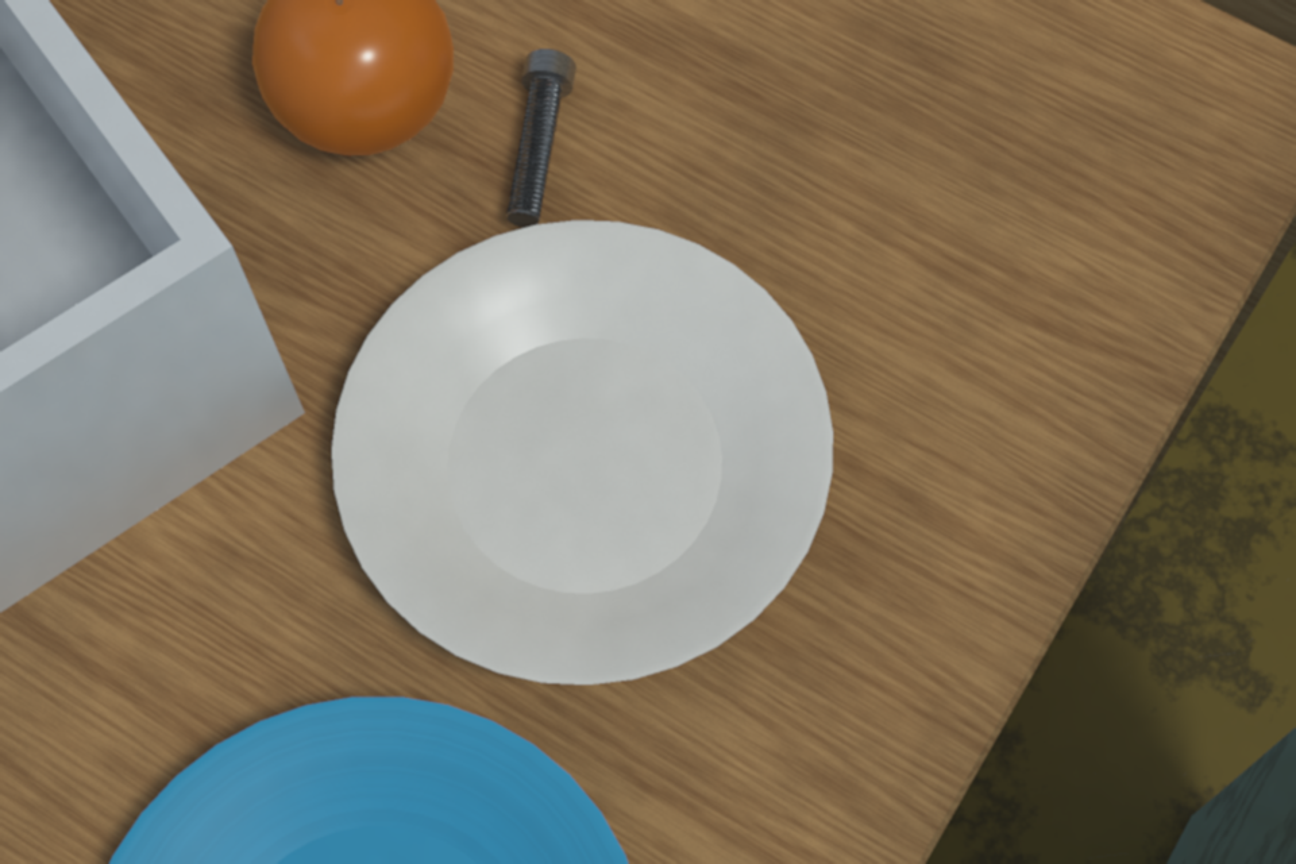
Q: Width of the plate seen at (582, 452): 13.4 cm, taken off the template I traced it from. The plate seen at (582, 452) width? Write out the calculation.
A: Physical span = 13.4 cm (as stated)
Answer: 13.4 cm
